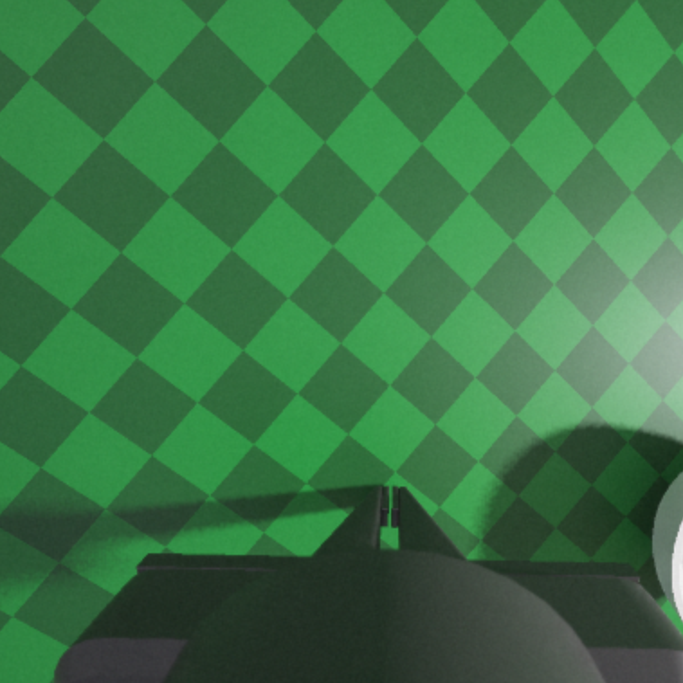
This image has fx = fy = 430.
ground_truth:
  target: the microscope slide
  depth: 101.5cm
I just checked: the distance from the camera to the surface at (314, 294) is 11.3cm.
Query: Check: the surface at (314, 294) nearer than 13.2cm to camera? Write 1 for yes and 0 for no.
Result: 1
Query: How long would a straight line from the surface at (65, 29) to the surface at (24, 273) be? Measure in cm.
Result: 5.3
